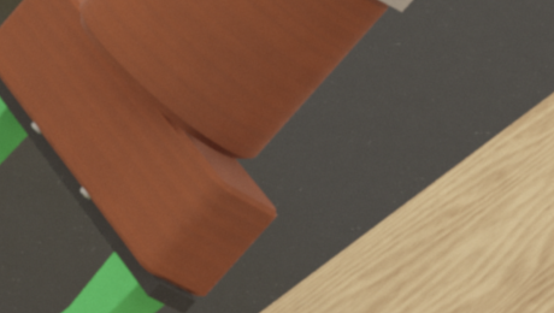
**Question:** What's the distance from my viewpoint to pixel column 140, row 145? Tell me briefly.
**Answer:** Around 92.4 cm.

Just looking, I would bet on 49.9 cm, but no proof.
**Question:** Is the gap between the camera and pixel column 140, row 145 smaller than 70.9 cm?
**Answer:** No

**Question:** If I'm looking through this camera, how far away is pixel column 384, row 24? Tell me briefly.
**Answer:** Maybe 463.5 cm.

